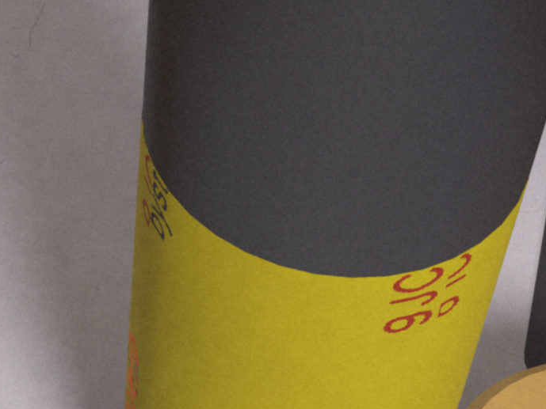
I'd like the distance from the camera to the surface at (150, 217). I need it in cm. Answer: 34.2 cm
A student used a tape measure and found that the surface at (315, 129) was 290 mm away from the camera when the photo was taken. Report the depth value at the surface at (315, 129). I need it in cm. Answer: 29 cm
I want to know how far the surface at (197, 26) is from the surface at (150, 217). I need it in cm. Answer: 5.7 cm
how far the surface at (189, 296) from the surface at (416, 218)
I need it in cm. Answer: 5.4 cm
